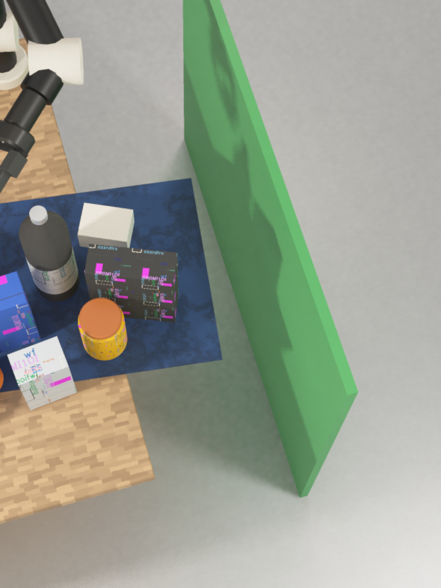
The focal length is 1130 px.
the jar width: 0.08 metres.
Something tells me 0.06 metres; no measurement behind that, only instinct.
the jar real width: 0.08 metres.
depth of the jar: 2.07 metres.
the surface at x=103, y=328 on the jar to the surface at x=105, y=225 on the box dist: 0.25 metres.
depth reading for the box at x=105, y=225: 2.22 metres.
